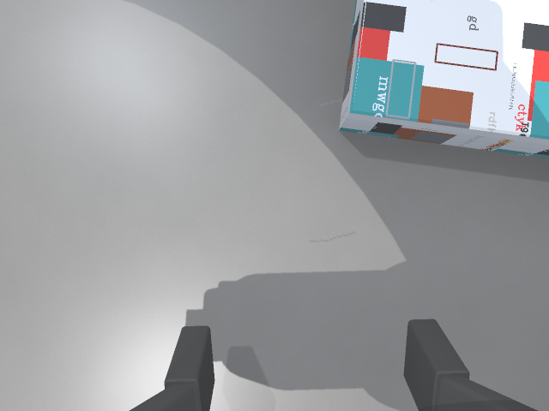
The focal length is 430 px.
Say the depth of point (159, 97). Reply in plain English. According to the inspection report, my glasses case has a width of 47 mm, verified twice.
Roughly 171 mm from the viewpoint.

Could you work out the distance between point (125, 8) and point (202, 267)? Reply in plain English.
Straight line: 108 mm.

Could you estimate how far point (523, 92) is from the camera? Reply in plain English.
Maybe 144 mm.

